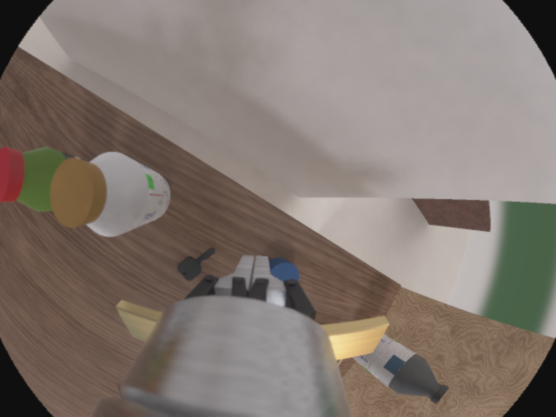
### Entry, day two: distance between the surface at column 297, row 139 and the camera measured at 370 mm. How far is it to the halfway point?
185 mm.

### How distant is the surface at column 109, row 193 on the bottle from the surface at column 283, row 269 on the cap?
133 mm.

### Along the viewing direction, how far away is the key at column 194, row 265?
136 mm.

